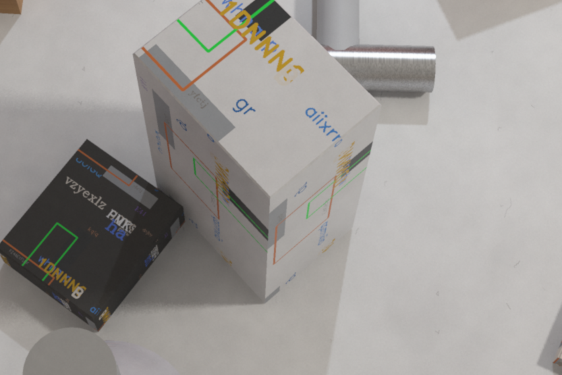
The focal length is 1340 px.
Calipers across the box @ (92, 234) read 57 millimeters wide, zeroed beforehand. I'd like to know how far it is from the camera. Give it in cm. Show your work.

True size = 5.7 cm (your figure)
Endpoints: (41, 193), (143, 274)
Size in the image = sqrt((143 - 41)^2 + (274 - 193)^2) = 130 px
Distance = focal length * true size / size in the image = 1340 * 5.7 / 130 = 58.8 cm
